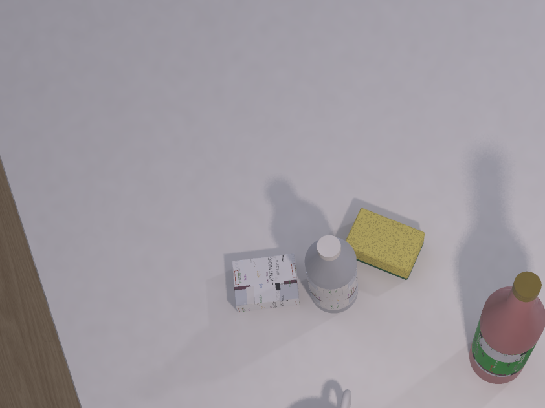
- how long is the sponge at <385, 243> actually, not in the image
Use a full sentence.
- Along its longest axis, the sponge at <385, 243> measures 101 mm.
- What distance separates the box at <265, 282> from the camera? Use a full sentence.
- Relative to the camera, the box at <265, 282> sits at a depth of 1379 mm.
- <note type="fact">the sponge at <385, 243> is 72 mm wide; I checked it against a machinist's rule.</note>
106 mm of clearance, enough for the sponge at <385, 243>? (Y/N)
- Y.
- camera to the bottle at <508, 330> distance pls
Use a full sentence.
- The distance between the lens and the bottle at <508, 330> is 1160 mm.
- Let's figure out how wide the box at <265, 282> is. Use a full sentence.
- Measured across, the box at <265, 282> comes to 88 mm.
